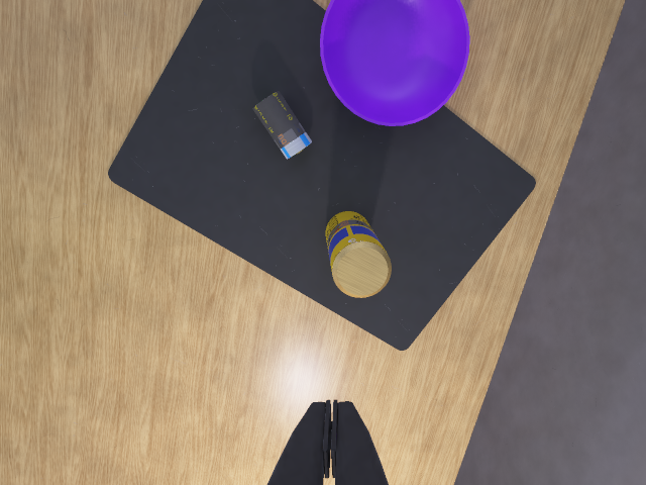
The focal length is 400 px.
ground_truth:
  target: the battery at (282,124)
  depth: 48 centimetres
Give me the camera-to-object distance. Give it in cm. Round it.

48

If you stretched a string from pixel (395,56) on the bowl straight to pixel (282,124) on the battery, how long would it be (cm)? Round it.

17

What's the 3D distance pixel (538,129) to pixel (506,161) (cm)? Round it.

6

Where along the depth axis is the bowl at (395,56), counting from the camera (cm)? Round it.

49

